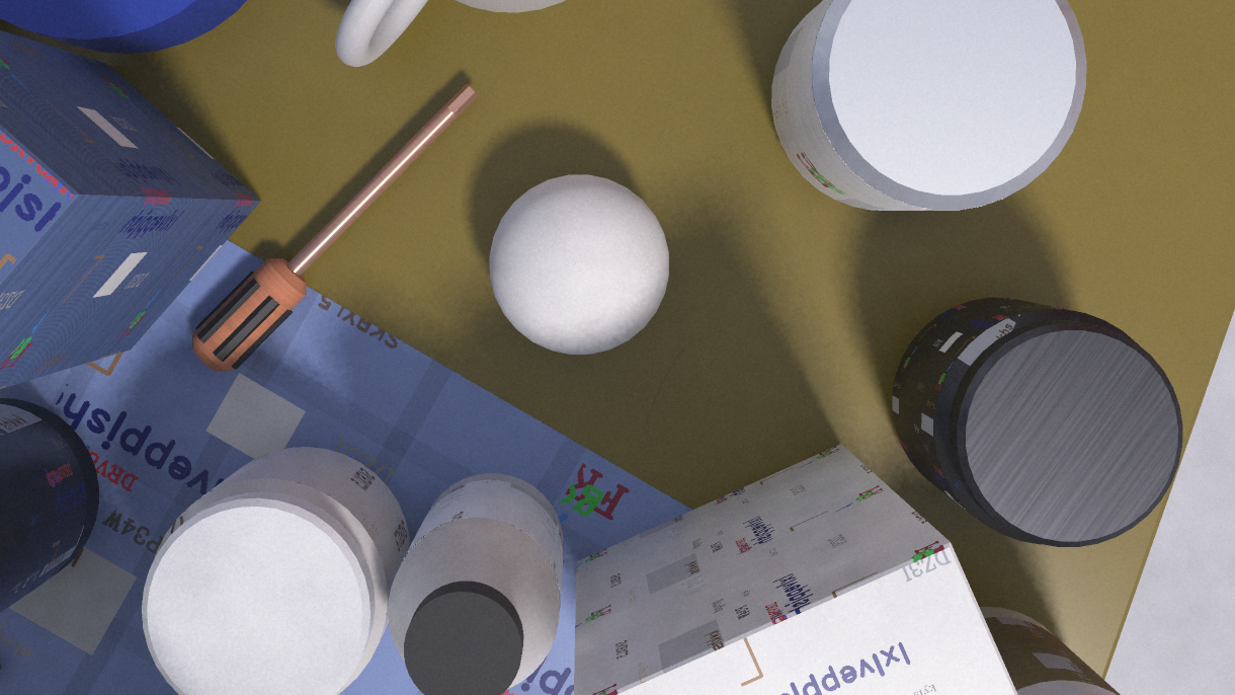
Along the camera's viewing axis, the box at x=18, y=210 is 37 centimeters out.
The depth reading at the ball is 52 centimeters.
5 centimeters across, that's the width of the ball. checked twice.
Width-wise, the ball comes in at 5 centimeters.
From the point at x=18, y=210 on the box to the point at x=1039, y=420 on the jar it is 25 centimeters.
